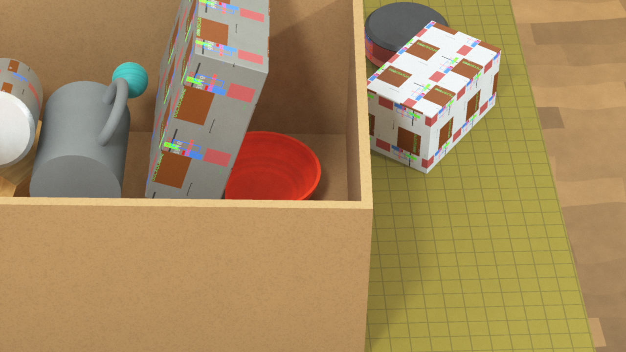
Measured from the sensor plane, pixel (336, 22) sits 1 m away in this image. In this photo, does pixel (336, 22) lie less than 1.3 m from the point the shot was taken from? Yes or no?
yes
